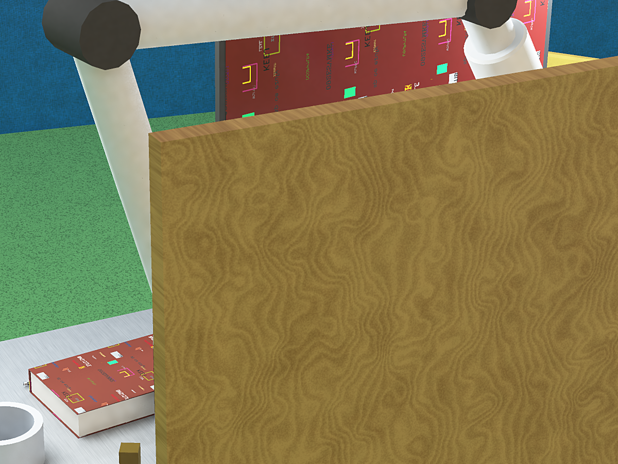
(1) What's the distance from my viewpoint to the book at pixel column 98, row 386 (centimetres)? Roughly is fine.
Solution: 188 centimeters.
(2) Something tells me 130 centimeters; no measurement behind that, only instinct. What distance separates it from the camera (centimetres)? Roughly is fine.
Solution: 188 centimeters.
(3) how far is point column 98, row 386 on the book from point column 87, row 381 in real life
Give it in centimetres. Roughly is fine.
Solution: 2 centimeters.
